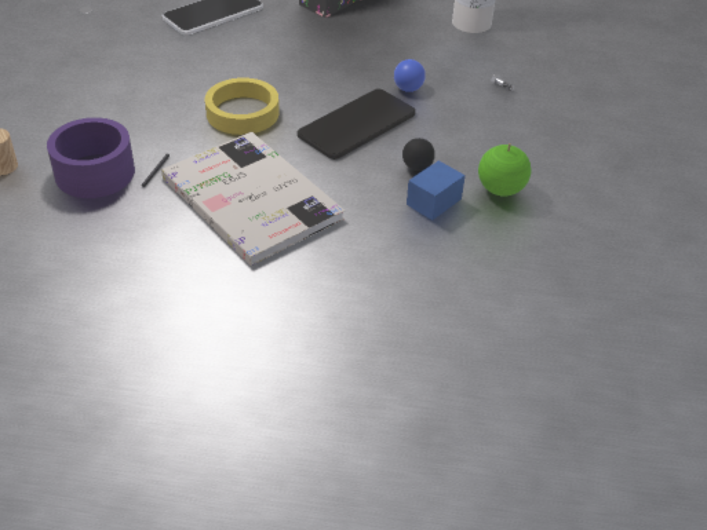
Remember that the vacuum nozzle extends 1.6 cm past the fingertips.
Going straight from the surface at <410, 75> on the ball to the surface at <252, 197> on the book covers 31 cm.
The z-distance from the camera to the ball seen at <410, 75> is 120 cm.
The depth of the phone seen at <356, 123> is 116 cm.
